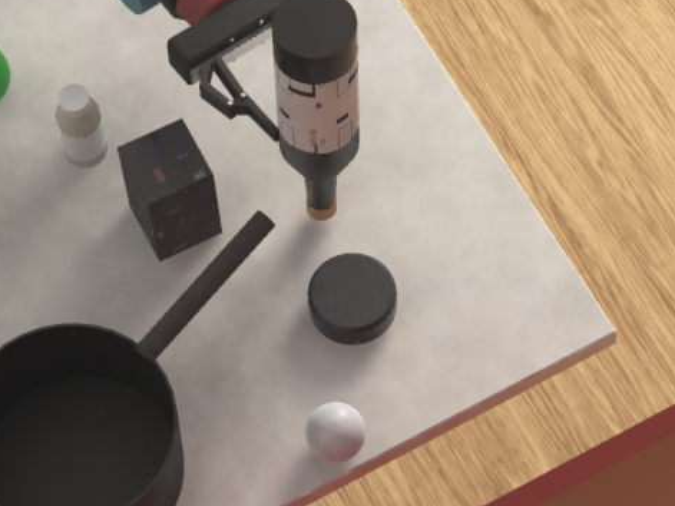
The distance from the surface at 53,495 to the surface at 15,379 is 11 cm.
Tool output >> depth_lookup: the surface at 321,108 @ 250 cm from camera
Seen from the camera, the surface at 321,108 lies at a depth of 250 cm.
